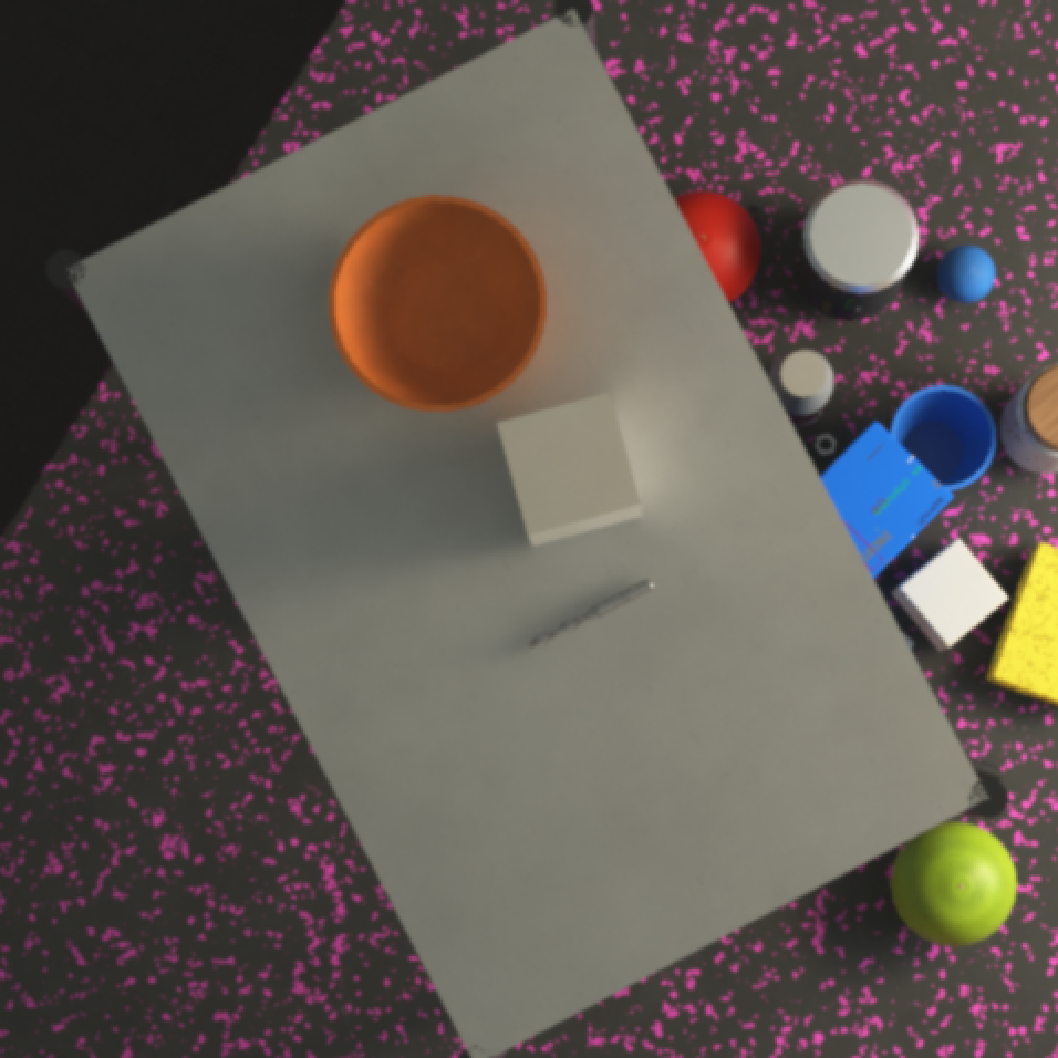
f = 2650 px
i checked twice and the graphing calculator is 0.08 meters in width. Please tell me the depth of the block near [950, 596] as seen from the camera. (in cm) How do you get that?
Physical size ≈ 5.6 cm
Edge pixels: (916, 623), (981, 569)
Size in the image = √((981 − 916)² + (623 − 569)²) = 85 px
Depth = focal length × physical size / size in the image = 2650 × 5.6 / 85 = 174.6 cm
